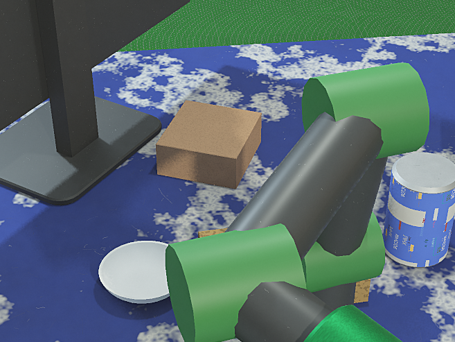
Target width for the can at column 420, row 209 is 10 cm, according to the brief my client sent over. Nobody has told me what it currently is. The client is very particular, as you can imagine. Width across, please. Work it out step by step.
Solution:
Distance ≈ 102.9 cm
Endpoints: (387, 204), (453, 216)
Size in pixels = √((453 - 387)² + (216 - 204)²) = 67 px
Focal length ≈ 960 px
True size = distance · size in pixels / focal length = 102.9 · 67 / 960 = 7.2 cm
